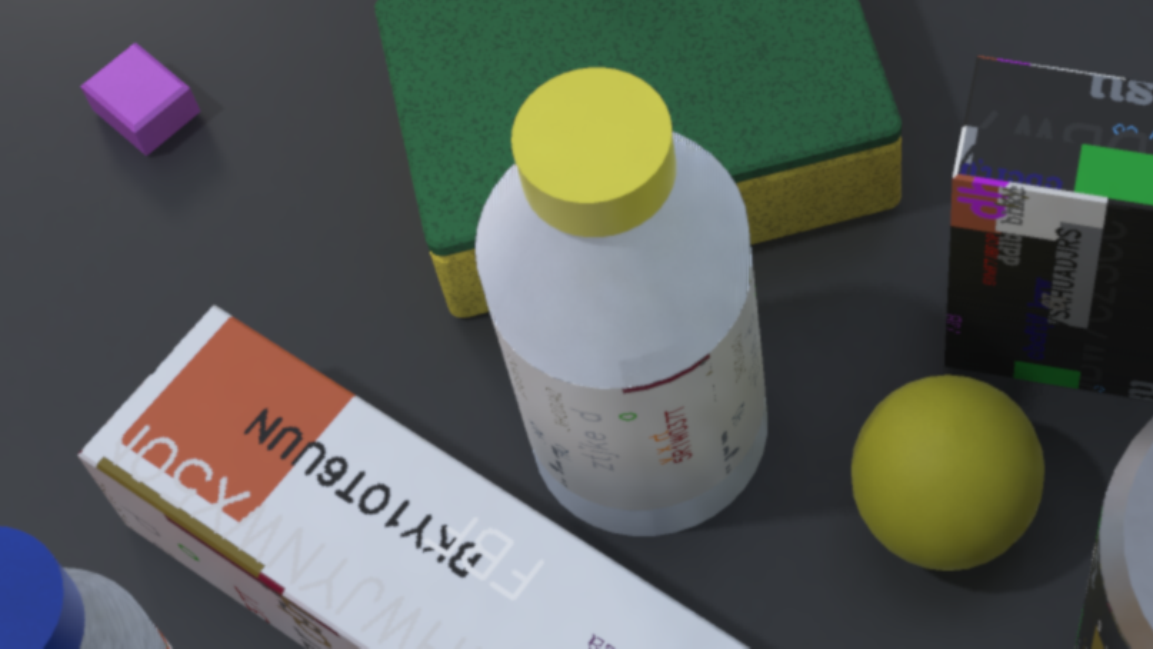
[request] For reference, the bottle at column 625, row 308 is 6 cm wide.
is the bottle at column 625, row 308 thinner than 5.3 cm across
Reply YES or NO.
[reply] NO
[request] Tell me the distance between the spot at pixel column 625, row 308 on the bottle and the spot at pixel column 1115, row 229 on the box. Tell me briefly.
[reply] 12 cm
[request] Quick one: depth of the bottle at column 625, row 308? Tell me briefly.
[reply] 52.2 cm.
